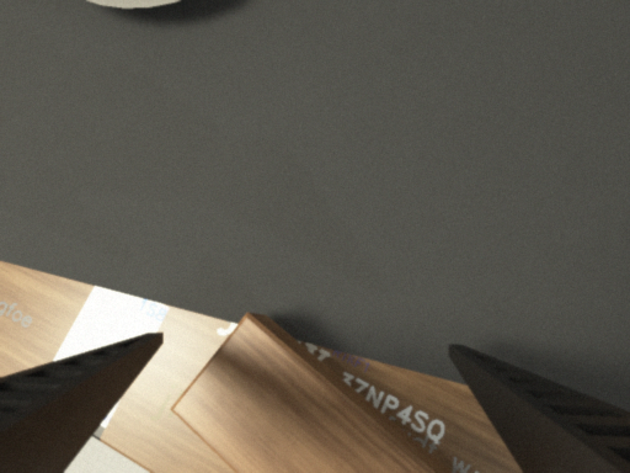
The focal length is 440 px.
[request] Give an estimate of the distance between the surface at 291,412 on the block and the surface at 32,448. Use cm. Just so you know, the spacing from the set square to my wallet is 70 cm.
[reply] 8 cm
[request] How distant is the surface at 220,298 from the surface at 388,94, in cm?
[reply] 12 cm
